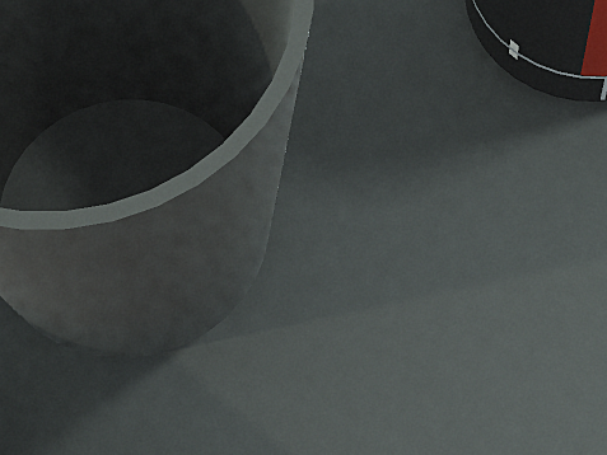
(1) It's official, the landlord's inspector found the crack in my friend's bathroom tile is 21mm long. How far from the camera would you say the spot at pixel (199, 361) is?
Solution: 443mm from the camera.
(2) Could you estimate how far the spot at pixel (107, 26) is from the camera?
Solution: Roughly 435mm.
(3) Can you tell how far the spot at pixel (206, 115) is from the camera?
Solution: About 454mm from the camera.
